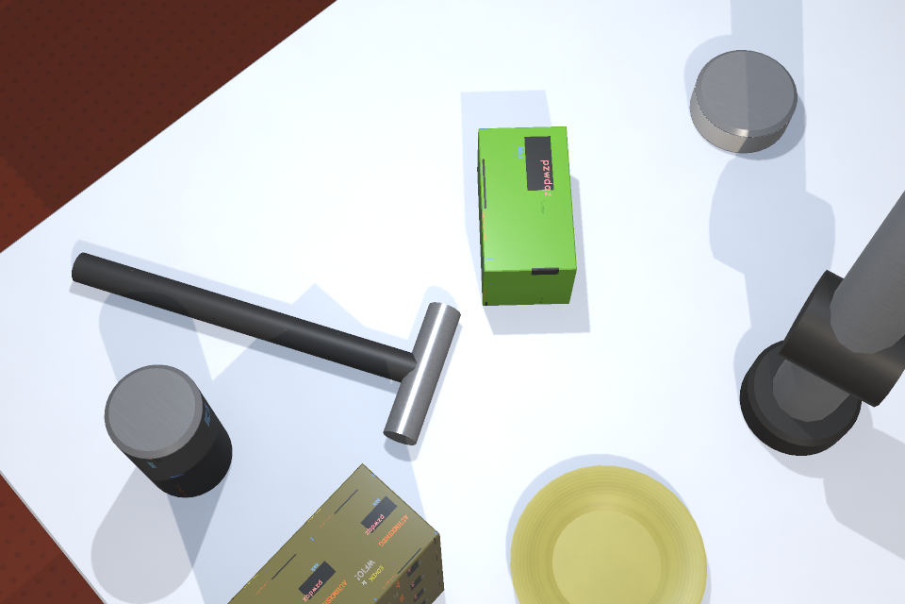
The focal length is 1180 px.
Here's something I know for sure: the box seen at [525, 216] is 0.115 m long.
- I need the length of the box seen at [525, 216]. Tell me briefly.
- It's 0.115 m long.
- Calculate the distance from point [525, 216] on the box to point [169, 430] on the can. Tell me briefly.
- It comes to 0.257 m.
